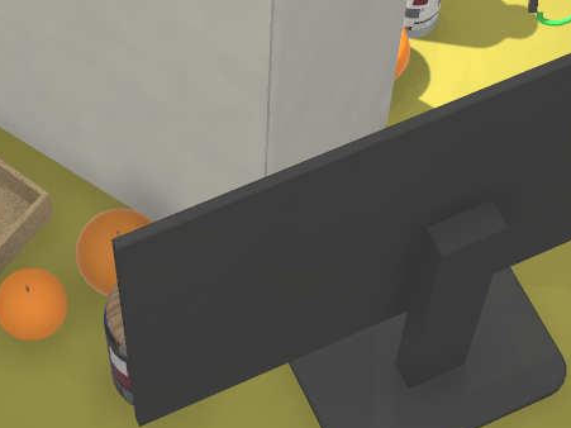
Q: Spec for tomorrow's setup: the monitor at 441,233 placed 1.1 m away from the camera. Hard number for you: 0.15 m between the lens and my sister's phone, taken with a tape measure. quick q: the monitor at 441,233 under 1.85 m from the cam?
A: Yes.
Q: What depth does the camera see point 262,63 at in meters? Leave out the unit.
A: 1.22
